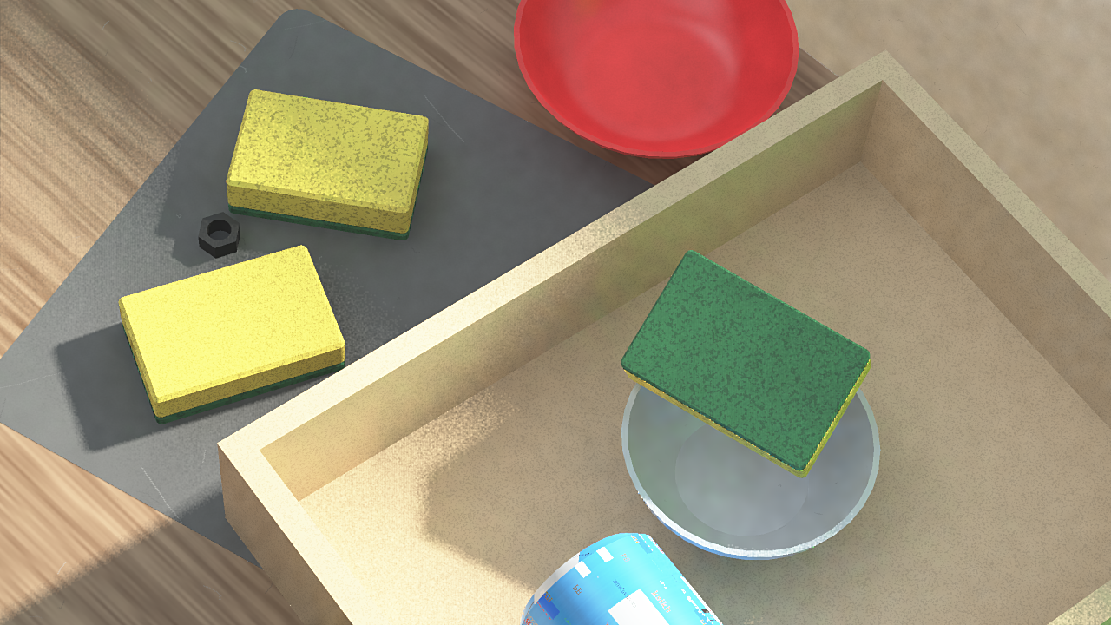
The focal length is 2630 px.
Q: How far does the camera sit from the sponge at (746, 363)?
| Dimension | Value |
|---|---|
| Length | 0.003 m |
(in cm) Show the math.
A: 0.003 m can't be right, so I'll go by the picture.
Physical span ≈ 10.1 cm
Endpoints: (653, 308), (840, 418)
Span in pixels = √((840 − 653)² + (418 − 308)²) = 217 px
Distance from the camera = focal length × physical span ÷ span in pixels = 2630 × 10.1 ÷ 217 = 122.4 cm
